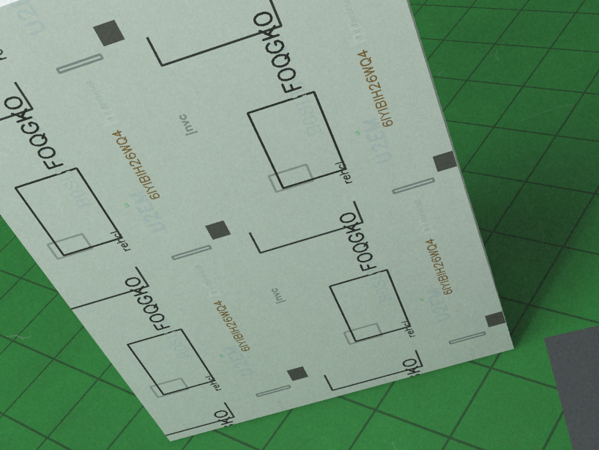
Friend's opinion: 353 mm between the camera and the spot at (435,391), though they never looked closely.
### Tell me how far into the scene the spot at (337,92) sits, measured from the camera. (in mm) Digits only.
301

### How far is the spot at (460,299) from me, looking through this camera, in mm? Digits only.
364

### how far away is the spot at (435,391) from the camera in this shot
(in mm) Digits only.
384

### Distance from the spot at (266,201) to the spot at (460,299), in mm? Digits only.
91

